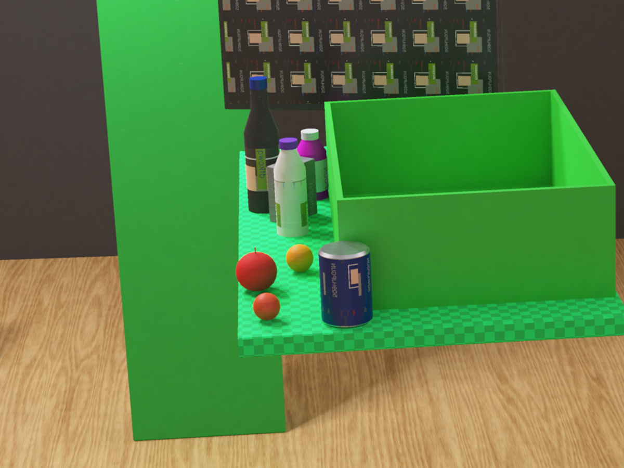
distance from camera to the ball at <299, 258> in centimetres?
The ball at <299, 258> has a depth from the camera of 297cm.
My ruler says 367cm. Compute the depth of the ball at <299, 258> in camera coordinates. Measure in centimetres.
The scene depth at the ball at <299, 258> is 367cm.
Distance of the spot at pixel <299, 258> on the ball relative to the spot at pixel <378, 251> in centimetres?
The straight-line distance between the spot at pixel <299, 258> on the ball and the spot at pixel <378, 251> is 27cm.
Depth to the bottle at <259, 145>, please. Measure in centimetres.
In camera coordinates, the bottle at <259, 145> has a depth of 403cm.
